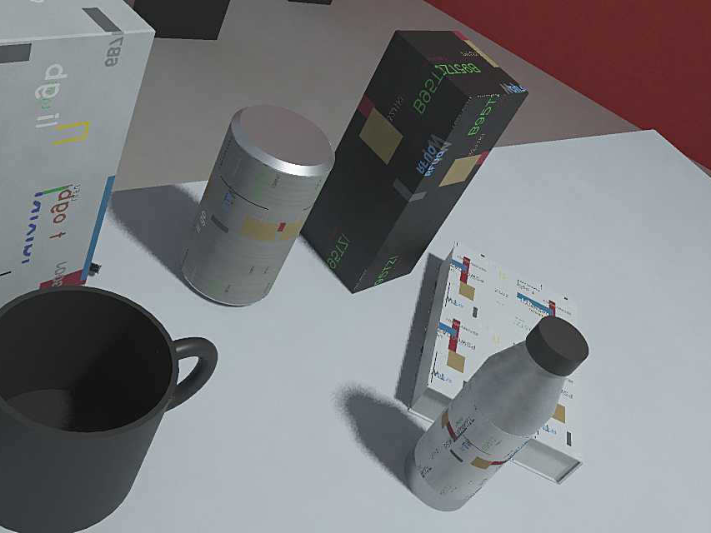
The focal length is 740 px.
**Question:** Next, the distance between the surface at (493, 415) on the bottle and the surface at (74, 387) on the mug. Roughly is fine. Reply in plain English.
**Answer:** Straight-line distance, the surface at (493, 415) on the bottle to the surface at (74, 387) on the mug: 9 inches.

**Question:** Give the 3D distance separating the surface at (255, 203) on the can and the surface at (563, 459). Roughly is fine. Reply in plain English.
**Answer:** Straight-line distance, the surface at (255, 203) on the can to the surface at (563, 459): 10 inches.

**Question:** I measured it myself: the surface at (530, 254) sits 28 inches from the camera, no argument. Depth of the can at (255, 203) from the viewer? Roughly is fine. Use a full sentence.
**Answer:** The z-distance from the camera to the can at (255, 203) is 17 inches.

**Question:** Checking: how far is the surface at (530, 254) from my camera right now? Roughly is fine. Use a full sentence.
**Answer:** The surface at (530, 254) has a depth from the camera of 28 inches.

